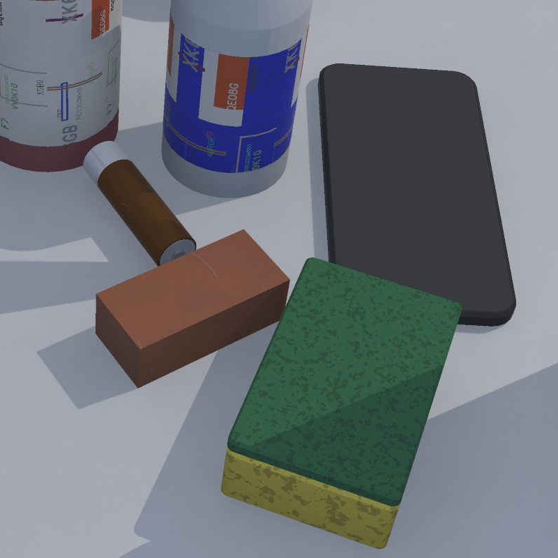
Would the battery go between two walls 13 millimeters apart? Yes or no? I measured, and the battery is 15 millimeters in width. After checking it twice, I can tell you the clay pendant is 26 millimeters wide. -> no
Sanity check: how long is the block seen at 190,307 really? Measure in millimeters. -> about 61 millimeters
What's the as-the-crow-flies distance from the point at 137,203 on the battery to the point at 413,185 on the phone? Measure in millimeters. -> about 103 millimeters
